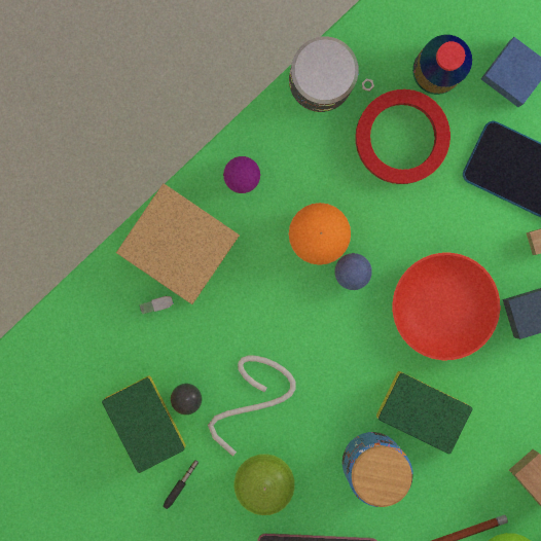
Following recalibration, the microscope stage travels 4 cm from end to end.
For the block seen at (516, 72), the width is 5 cm.
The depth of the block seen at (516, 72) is 199 cm.
